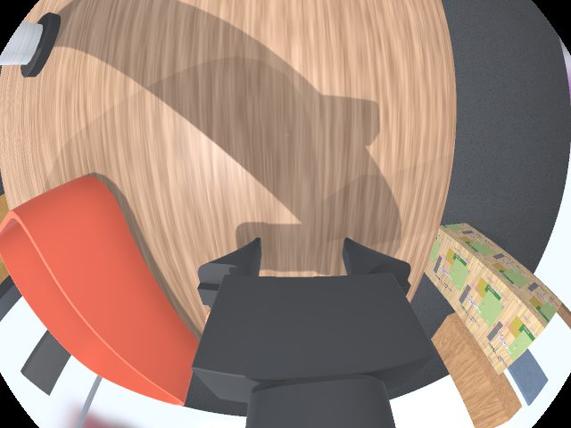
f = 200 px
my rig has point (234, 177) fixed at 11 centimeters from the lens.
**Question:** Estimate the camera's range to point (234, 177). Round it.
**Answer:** 11 centimeters.

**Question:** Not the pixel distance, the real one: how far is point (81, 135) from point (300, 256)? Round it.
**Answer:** 19 centimeters.

